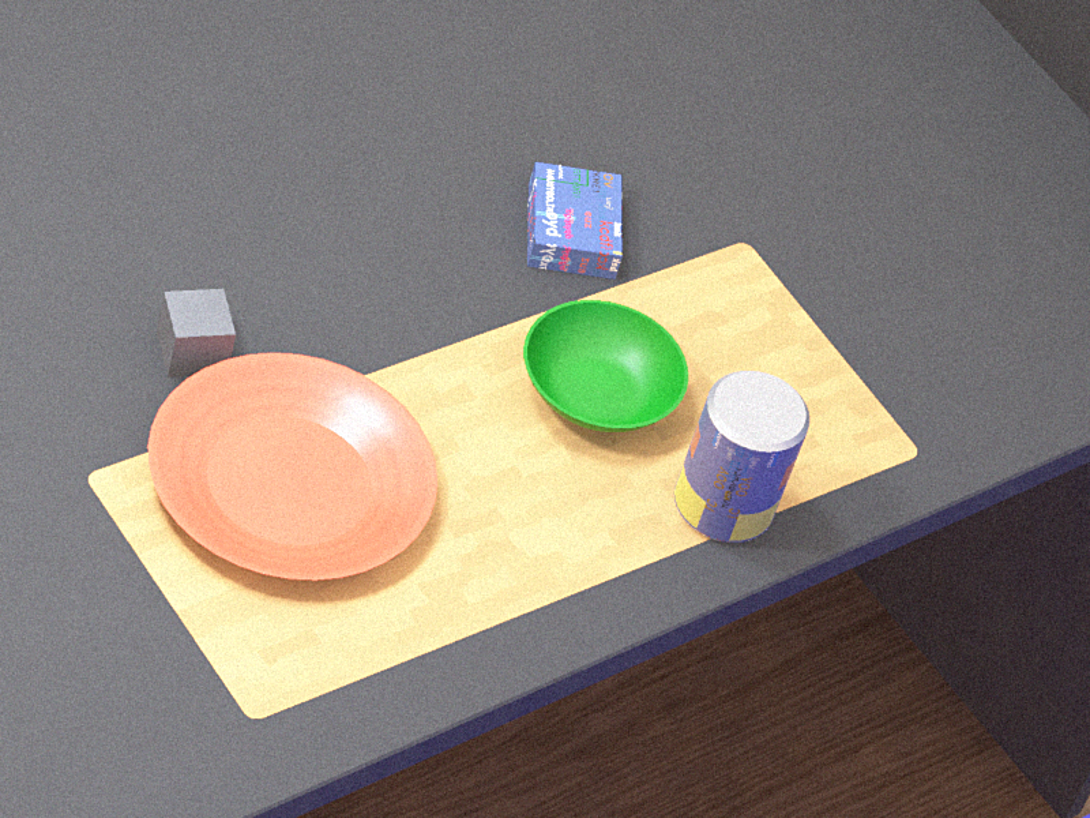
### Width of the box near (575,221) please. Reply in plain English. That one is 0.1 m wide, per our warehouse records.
Measured across, the box near (575,221) comes to 0.1 m.

